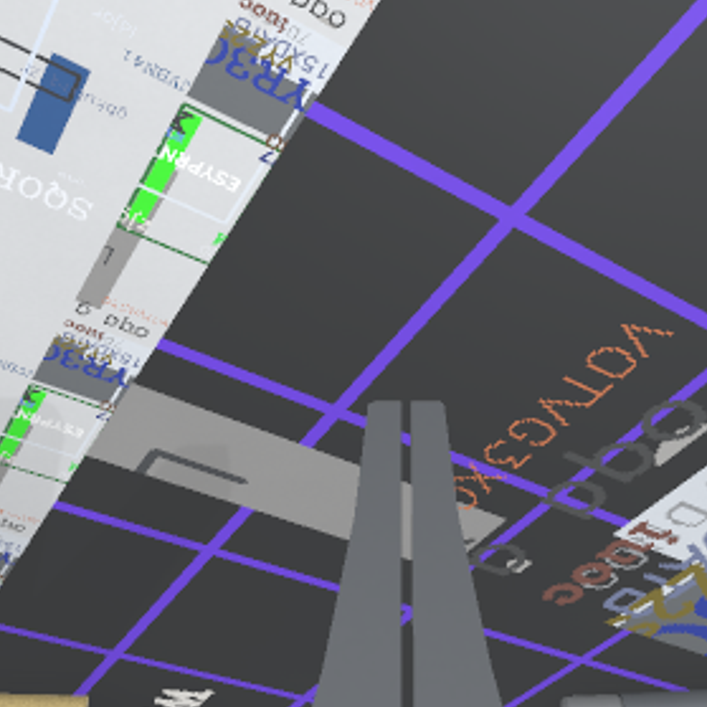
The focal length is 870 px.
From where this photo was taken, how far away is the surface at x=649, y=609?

About 19.8 centimetres.

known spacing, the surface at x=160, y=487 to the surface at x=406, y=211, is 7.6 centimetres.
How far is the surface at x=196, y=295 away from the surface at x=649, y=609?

About 13.1 centimetres.

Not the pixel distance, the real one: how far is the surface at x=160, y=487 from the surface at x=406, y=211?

7.6 centimetres.

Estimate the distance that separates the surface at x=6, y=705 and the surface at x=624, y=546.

About 14.8 centimetres.

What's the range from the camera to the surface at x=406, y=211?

About 11.9 centimetres.

